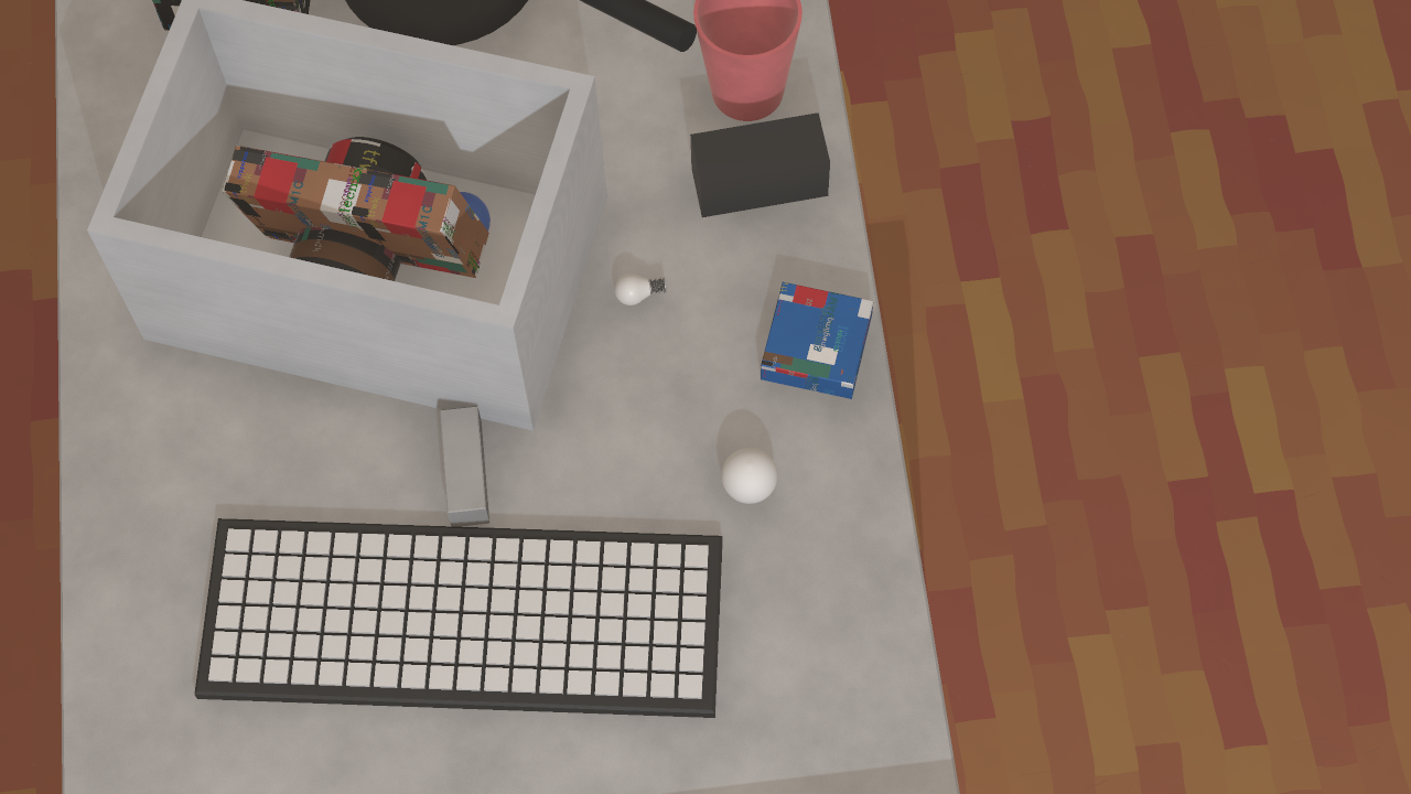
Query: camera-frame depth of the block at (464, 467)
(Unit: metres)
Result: It's 1.71 metres away.
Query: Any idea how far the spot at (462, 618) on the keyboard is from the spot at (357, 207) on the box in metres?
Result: The distance is about 0.29 metres.
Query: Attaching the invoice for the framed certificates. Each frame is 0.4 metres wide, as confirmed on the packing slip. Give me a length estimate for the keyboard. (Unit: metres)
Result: around 0.36 metres
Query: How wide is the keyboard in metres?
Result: 0.13 metres
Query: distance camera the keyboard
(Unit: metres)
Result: Somewhere near 1.68 metres.
